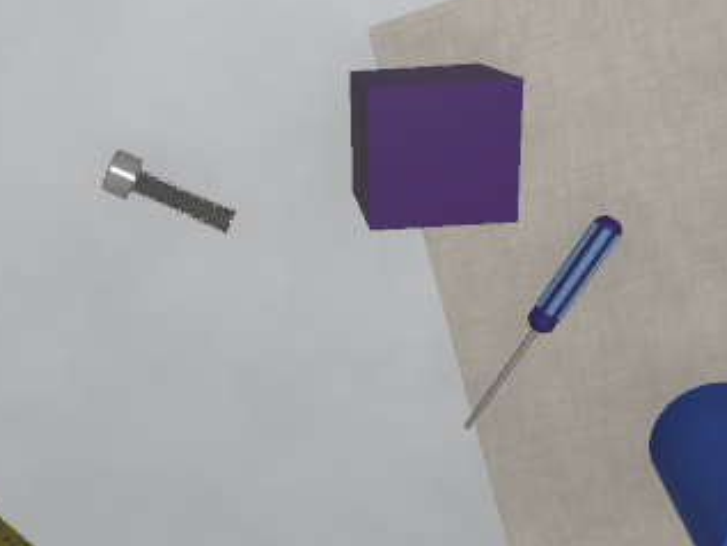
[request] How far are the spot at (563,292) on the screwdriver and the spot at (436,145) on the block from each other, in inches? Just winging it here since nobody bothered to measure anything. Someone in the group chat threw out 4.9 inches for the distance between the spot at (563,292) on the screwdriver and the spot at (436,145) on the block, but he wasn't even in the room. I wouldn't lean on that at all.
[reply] 4.4 inches.
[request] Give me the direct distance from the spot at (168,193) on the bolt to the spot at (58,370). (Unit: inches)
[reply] 4.2 inches.
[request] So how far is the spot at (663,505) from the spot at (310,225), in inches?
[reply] 9.1 inches.
